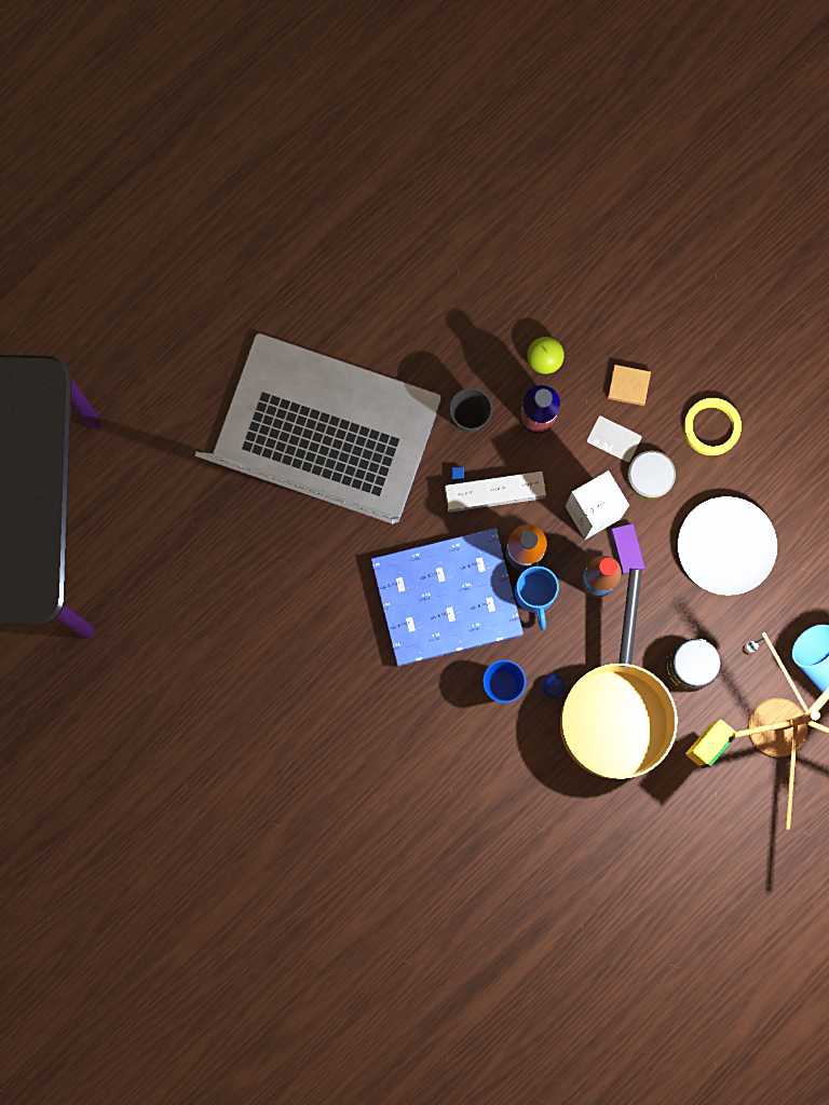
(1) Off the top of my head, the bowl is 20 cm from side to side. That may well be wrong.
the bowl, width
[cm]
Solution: 18 cm
